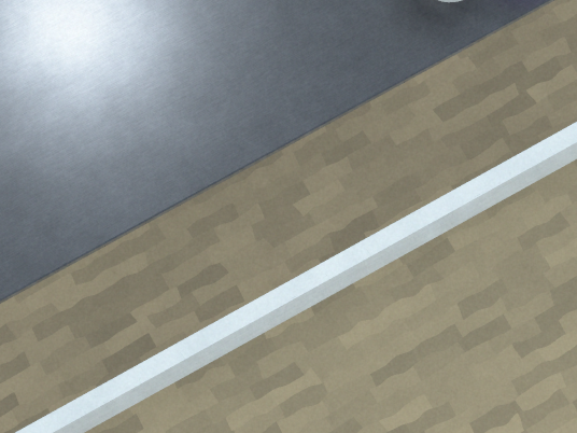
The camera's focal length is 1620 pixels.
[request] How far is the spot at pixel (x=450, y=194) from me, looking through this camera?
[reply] 6 feet.
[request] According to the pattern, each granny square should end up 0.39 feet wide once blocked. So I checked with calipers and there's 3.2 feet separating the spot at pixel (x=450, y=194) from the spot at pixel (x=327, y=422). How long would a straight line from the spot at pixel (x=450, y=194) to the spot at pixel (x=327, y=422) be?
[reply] 3.2 feet.
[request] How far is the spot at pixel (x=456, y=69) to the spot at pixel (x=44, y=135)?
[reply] 3.2 feet.
